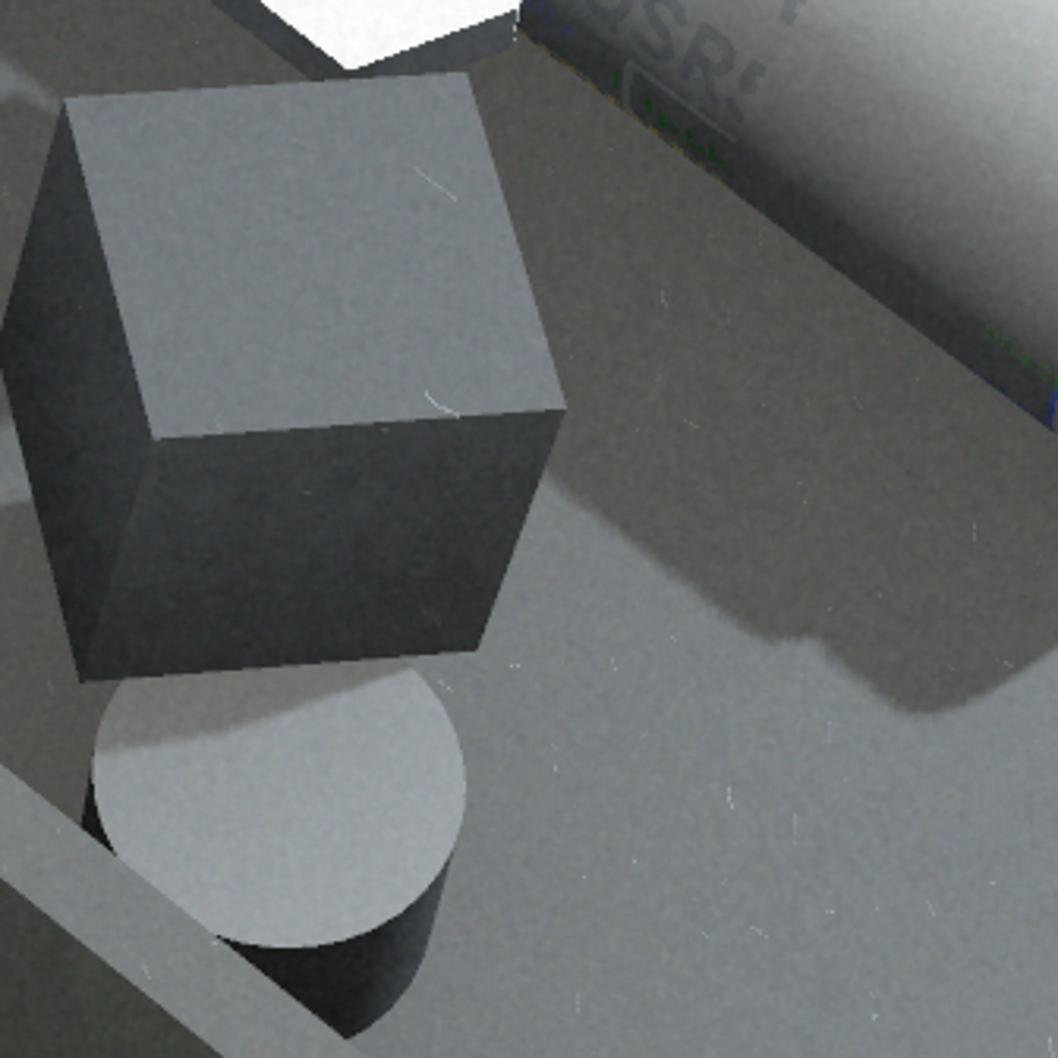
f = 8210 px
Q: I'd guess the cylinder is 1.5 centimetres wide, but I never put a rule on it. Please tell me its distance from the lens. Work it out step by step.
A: Actual span ≈ 4.4 cm
Opposite edges: (158, 677), (438, 901)
Span in pixels = √((438 - 158)² + (901 - 677)²) = 359 px
Distance = focal length · actual span / span in pixels = 8210 · 4.4 / 359 = 100.6 cm
